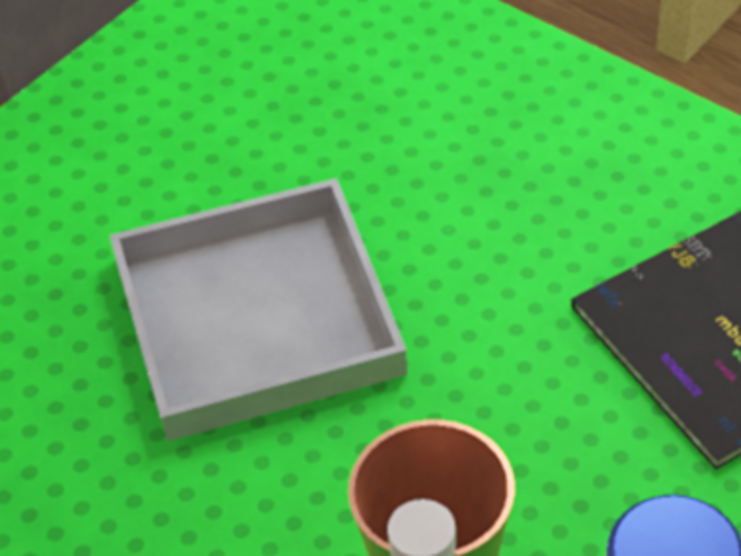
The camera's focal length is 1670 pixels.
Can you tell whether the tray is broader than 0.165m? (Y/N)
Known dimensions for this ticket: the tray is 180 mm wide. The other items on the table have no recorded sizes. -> Y
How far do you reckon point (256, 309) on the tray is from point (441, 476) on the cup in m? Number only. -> 0.256
